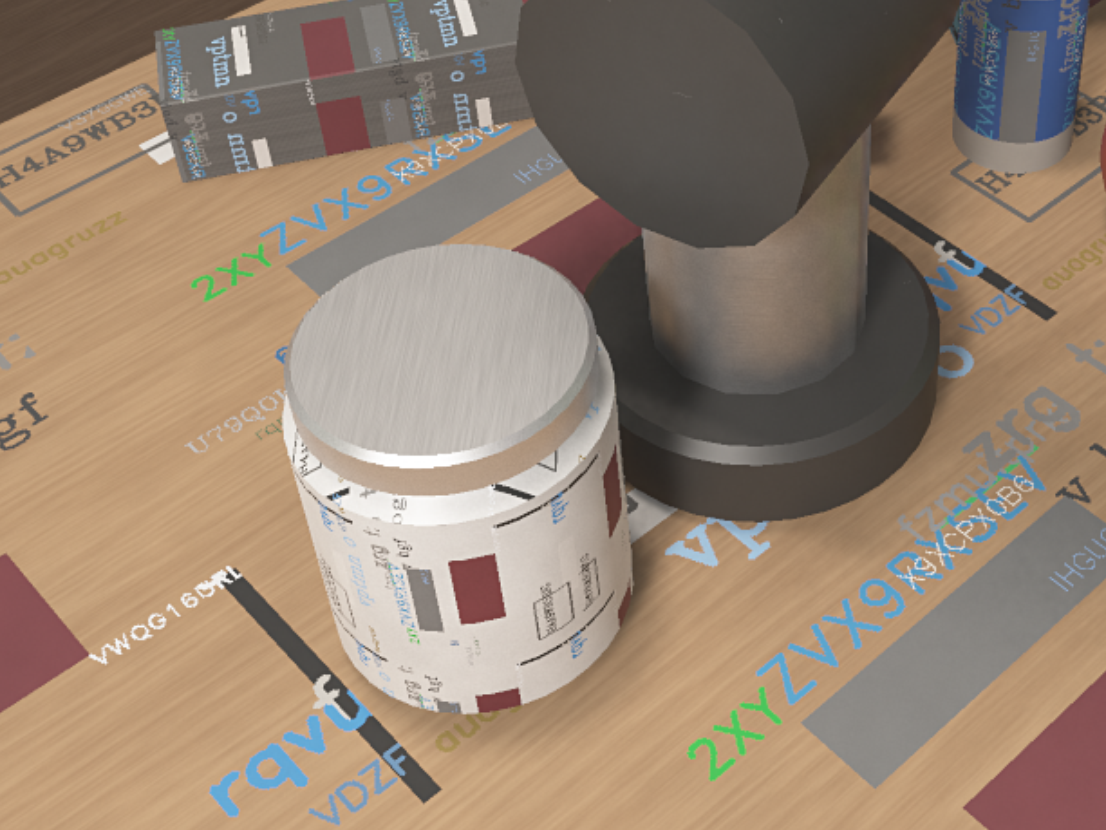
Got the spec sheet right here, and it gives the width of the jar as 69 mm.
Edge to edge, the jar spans 69 mm.
